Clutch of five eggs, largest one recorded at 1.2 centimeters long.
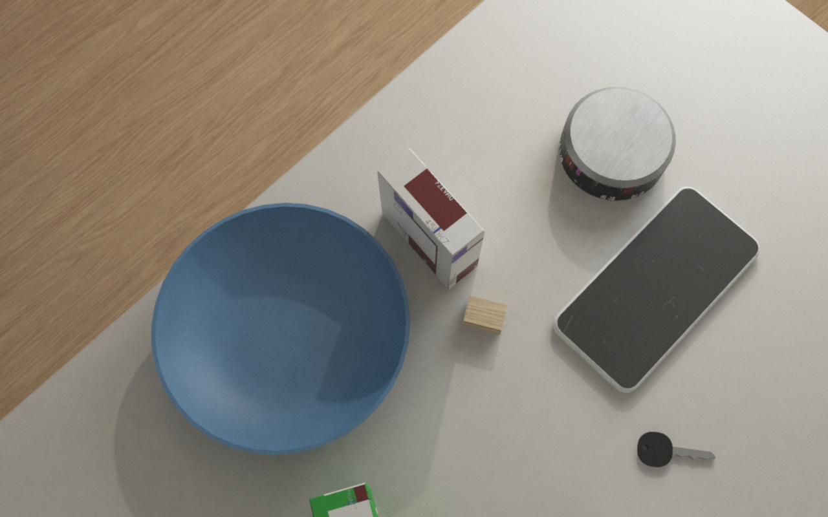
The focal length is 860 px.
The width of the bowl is 18 centimeters.
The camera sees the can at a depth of 65 centimeters.
